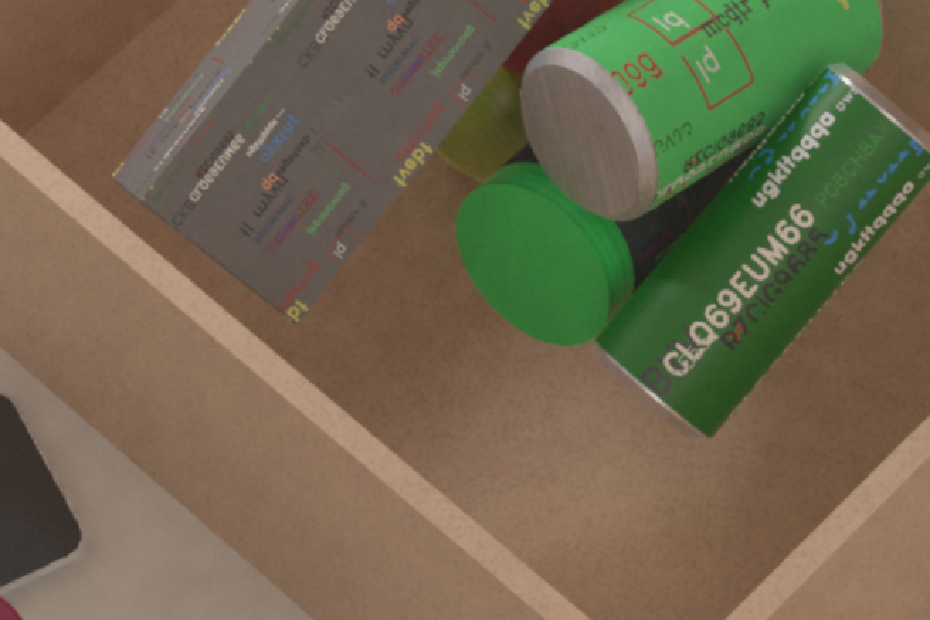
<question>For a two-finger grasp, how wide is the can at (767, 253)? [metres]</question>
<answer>Around 0.05 metres, I'd say.</answer>
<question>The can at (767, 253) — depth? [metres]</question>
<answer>The can at (767, 253) sits about 1.74 metres away.</answer>
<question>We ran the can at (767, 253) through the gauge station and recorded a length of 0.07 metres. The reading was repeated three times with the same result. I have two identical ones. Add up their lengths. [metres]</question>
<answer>That comes to 0.14 metres.</answer>
